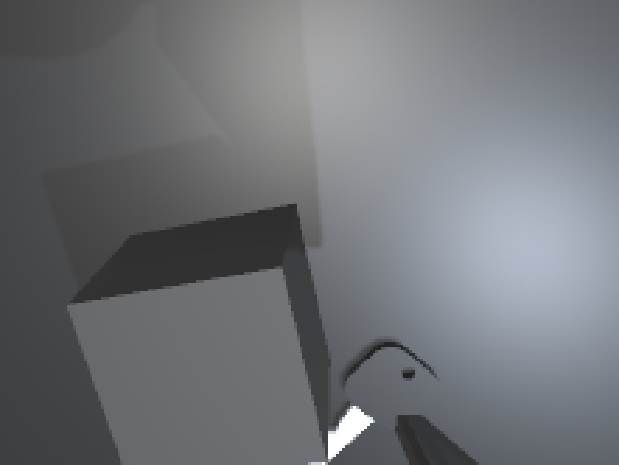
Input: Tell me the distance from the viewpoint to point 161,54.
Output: 178 mm.
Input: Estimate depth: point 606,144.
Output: 182 mm.
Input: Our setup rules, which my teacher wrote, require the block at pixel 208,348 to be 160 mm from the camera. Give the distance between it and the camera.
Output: 149 mm.
